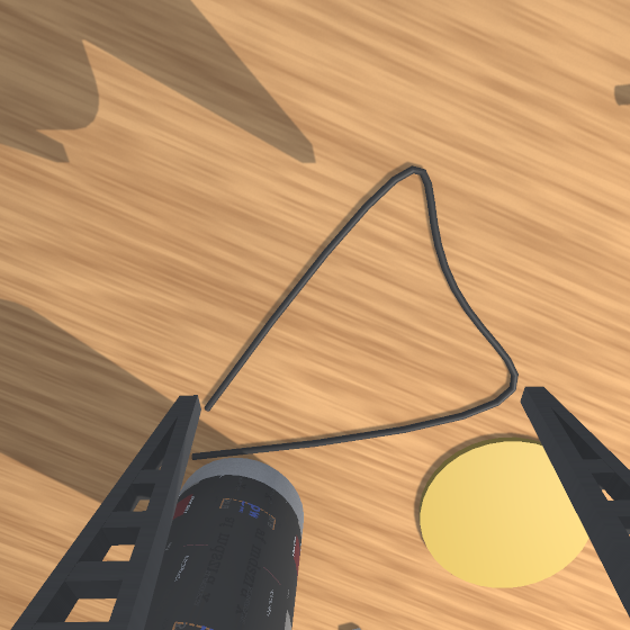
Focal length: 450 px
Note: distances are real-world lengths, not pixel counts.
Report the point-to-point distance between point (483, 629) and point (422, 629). 0.033 m
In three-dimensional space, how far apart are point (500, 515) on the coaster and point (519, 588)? 0.051 m
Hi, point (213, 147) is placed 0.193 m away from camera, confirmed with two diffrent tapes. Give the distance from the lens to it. 0.193 m
